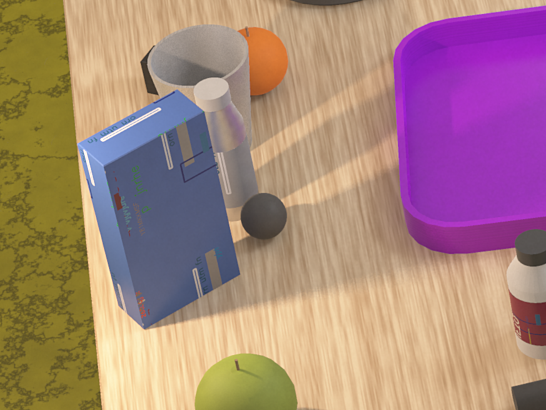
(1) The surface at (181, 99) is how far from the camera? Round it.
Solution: 2.7 m
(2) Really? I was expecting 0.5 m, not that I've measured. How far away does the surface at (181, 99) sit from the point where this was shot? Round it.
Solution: 2.7 m
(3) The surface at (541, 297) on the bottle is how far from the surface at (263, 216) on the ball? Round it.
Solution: 0.3 m
